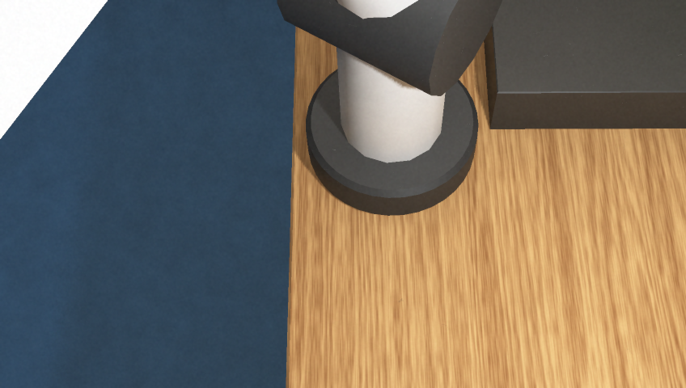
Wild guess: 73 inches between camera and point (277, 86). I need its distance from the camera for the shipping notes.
Depth: 72.3 inches.
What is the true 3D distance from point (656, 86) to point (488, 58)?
That's roughly 5 inches.
